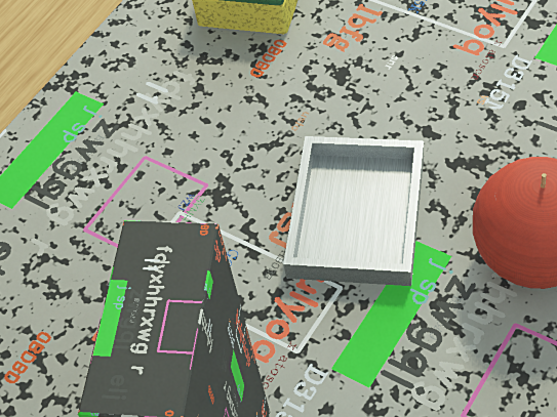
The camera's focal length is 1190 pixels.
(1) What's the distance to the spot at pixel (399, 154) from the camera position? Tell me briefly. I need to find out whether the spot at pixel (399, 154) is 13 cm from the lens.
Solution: It's about 76.1 cm away.
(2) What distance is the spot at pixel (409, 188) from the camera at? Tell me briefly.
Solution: 75.1 cm.
